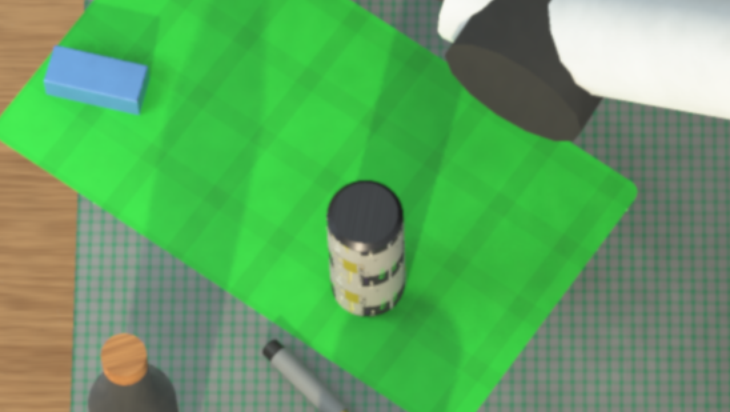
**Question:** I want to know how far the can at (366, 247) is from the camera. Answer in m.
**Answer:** About 3.37 m.

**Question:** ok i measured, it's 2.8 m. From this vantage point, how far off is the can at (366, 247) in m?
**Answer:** Based on your figure, 2.8 m.

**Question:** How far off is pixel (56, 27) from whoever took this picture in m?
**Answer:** The camera is 3.58 m from pixel (56, 27).

